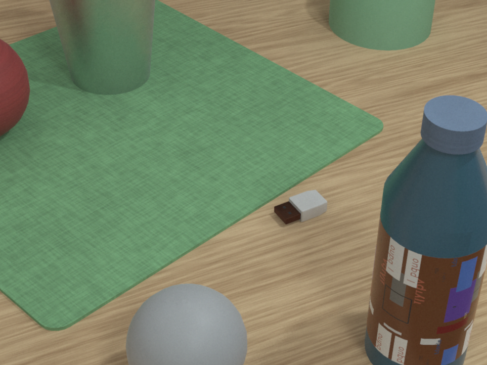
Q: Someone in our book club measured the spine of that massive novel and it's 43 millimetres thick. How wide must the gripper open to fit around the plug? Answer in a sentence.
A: The span of the plug from edge to edge is 18 millimetres.
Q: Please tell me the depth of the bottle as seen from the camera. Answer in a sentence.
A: Relative to the camera, the bottle sits at a depth of 444 millimetres.
